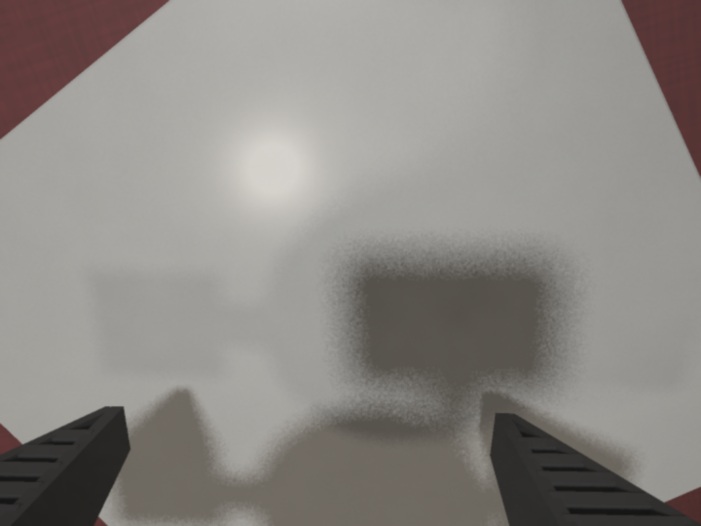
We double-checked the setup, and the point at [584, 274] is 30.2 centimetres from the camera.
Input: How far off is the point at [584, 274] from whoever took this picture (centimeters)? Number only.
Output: 30.2
